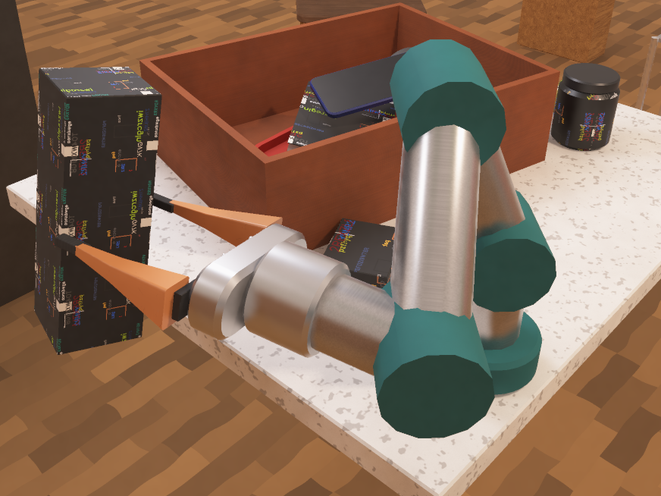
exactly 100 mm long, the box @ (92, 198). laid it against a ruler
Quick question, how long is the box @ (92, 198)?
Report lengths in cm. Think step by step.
Actual size ≈ 10.0 cm, as given
No estimate is needed, so the answer is 10.0 cm.
